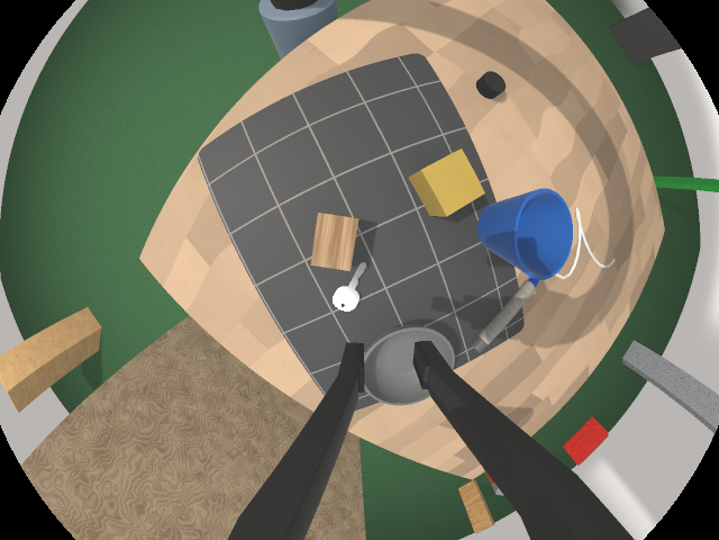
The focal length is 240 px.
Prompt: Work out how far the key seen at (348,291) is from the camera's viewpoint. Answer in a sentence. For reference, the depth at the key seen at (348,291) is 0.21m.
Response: I'll go with the given 0.21m.

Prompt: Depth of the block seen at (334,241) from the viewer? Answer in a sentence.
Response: The depth is 0.177m.

